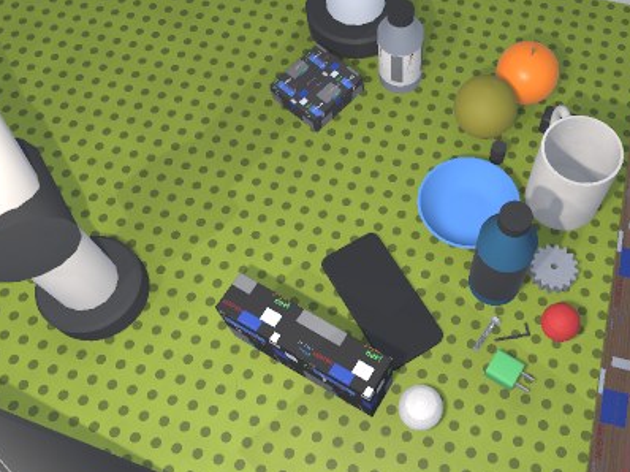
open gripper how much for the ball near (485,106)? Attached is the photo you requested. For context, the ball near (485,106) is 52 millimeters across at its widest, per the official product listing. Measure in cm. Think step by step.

Real size = 5.2 cm, as given
No estimate is needed, so the answer is 5.2 cm.
